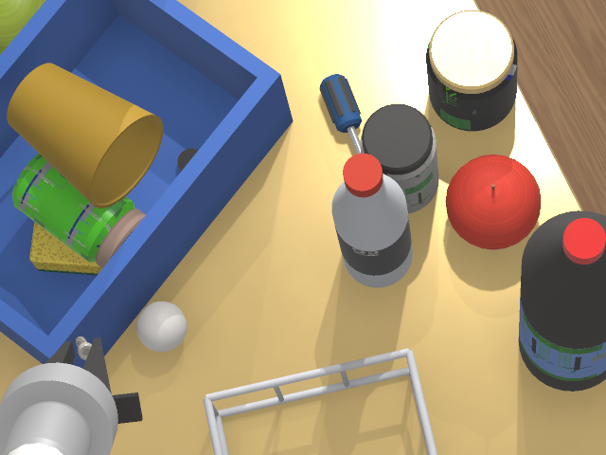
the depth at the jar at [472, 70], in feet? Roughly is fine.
Its depth is about 6 feet.
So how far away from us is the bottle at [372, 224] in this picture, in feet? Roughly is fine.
Depth: 6 feet.
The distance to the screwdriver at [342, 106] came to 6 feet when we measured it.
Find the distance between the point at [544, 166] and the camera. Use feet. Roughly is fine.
Depth: 6 feet.
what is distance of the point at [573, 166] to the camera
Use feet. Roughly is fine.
8 feet.
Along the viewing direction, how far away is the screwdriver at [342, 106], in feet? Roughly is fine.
I'll go with the given 6 feet.
